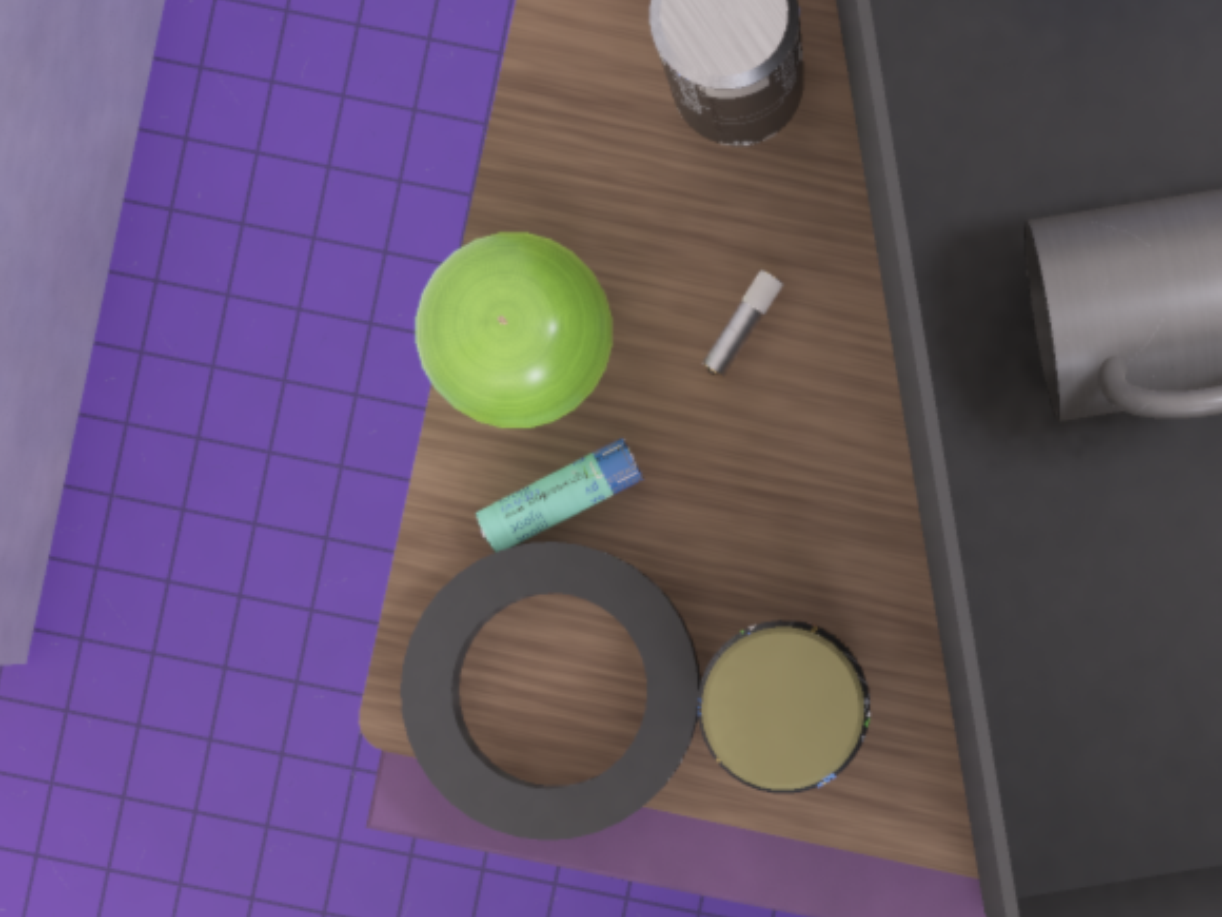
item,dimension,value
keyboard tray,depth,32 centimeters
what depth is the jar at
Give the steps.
True span ~ 6.1 cm
Edge pixels: (698, 707), (869, 707)
Span in pixels = 869 - 698 = 171 px
Focal length ~ 2950 px
Distance from the camera = focal length * true span / span in pixels = 2950 * 6.1 / 171 = 105.2 cm
